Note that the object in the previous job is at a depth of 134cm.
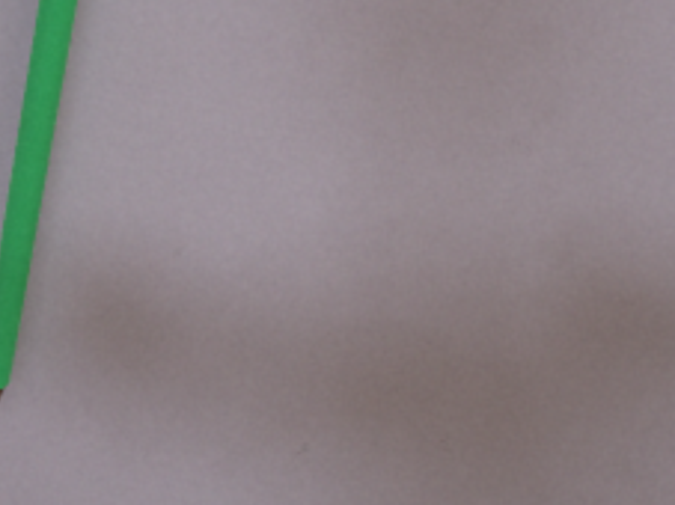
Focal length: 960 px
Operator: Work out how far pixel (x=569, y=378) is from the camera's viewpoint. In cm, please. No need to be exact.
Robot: Roughly 24cm
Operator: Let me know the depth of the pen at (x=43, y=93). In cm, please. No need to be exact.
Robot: Roughly 18cm
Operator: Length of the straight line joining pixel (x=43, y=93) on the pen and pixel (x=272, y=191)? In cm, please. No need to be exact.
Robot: Roughly 5cm
